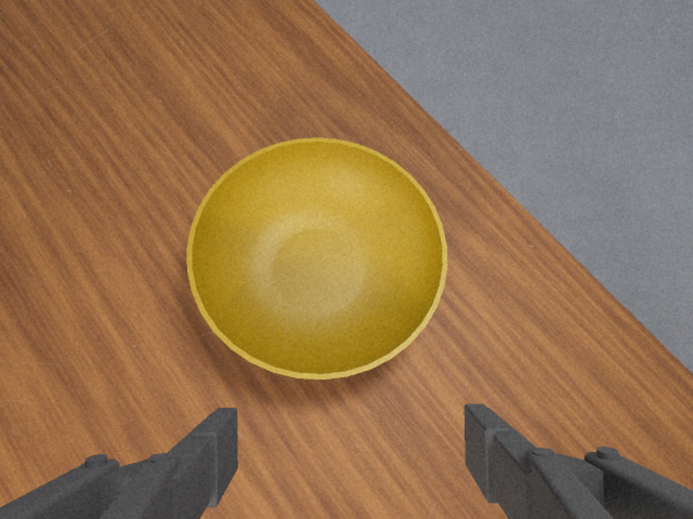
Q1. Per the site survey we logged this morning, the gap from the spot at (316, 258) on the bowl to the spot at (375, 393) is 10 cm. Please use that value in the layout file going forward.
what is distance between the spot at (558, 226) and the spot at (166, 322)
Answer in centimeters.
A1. 107.7cm

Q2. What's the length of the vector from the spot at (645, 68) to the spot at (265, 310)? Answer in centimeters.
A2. 152.6cm

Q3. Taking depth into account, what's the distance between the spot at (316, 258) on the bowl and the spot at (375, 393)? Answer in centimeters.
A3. 10cm

